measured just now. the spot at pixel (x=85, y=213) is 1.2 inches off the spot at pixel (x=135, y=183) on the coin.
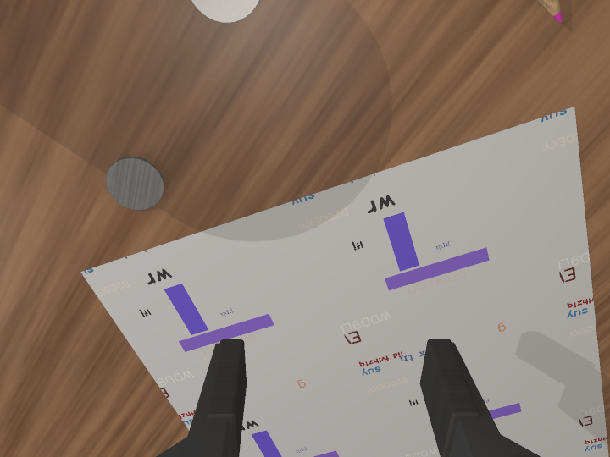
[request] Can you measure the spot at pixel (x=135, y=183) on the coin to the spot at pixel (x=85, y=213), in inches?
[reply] 1.2 inches
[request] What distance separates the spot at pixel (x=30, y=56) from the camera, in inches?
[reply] 8 inches
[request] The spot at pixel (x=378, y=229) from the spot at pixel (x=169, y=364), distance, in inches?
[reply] 5.4 inches
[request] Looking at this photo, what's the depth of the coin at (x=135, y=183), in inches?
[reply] 8.9 inches
